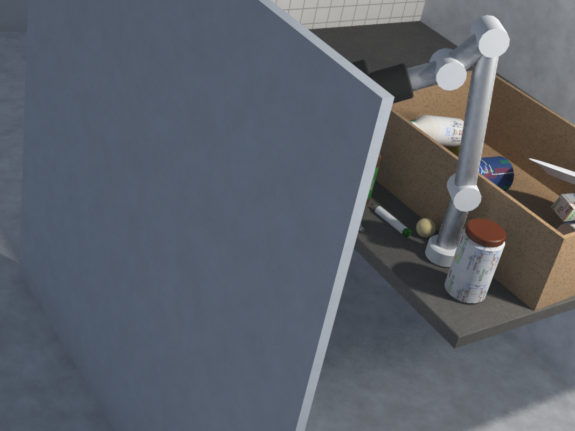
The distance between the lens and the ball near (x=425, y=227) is 1.92 m.
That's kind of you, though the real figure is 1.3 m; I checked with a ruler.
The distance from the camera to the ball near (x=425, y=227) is 1.3 m.
